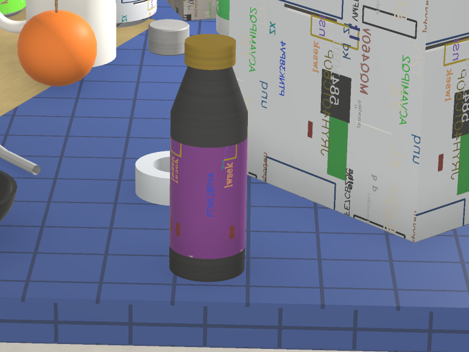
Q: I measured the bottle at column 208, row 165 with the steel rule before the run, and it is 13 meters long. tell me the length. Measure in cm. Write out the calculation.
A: 13 meters can't be right, so I'll go by the picture.
Depth ~ 117.7 cm
Opposite edges: (207, 281), (209, 33)
Apparent size = sqrt((209 - 207)**2 + (281 - 33)**2) = 248 px
Focal length ~ 1980 px
Physical size = depth * apparent size / focal length = 117.7 * 248 / 1980 = 14.7 cm
